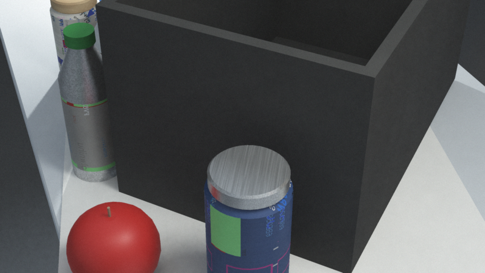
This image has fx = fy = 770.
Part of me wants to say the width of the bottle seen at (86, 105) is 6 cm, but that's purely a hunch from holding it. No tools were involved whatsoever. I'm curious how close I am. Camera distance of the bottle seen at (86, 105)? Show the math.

Physical size ≈ 4.6 cm
Edges: (62, 105), (107, 100)
Size in pixels = √((107 - 62)² + (105 - 100)²) = 45 px
Distance = focal length × physical size / size in pixels = 770 × 4.6 / 45 = 78.7 cm
